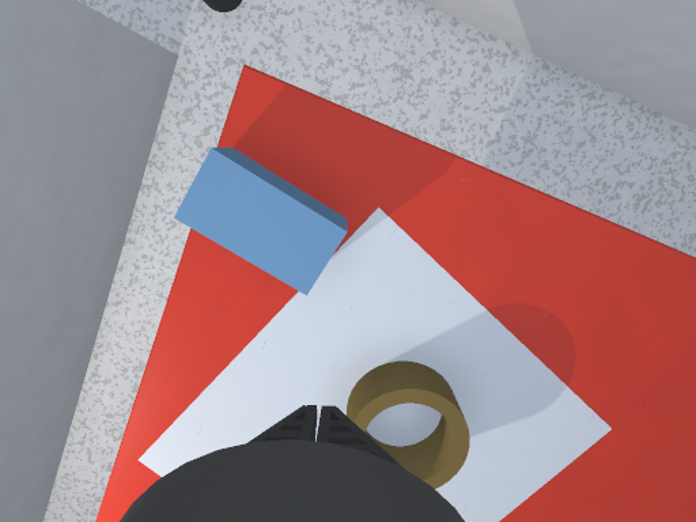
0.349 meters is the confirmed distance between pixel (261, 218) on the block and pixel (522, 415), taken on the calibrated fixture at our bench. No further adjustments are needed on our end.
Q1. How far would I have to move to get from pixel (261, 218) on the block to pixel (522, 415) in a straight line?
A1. 0.349 meters

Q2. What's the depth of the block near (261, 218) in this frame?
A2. Approx. 0.361 meters

